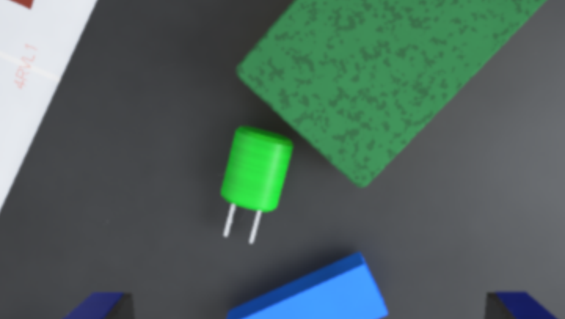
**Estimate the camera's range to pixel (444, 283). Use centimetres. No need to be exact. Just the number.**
27

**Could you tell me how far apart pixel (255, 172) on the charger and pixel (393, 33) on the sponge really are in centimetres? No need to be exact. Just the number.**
8

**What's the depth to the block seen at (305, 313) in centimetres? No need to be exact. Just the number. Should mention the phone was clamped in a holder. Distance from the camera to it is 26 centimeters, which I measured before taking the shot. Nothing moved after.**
26

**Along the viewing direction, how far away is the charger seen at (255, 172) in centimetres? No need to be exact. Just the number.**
25

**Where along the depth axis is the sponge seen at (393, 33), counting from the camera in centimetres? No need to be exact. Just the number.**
22

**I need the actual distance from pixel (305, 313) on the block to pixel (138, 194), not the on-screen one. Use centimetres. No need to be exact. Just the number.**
10

